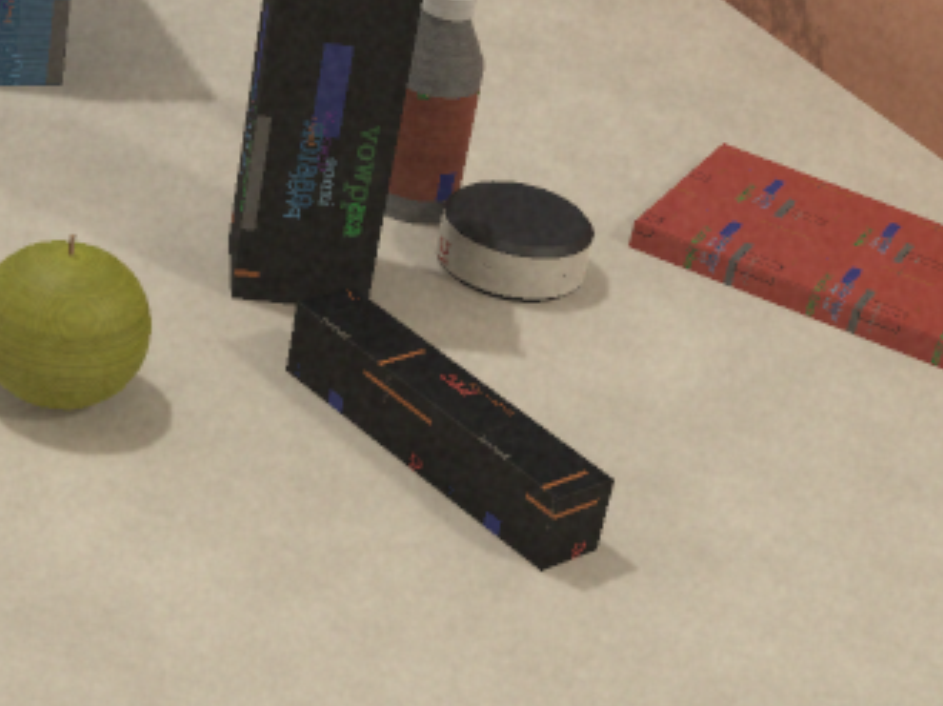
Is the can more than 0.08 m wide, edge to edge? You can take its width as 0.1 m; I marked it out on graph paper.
yes
